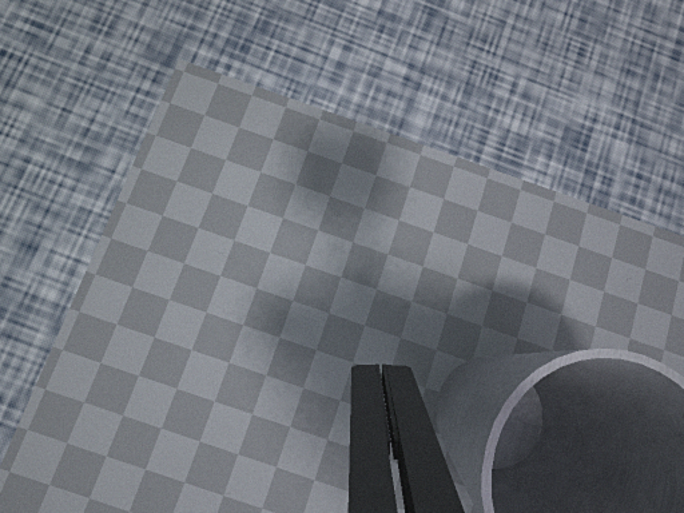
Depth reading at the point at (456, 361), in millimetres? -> It's about 215 mm away.
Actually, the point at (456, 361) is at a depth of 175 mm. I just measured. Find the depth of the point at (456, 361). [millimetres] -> Using the given value, 175 mm.
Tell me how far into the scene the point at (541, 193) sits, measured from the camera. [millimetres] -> 188 mm.
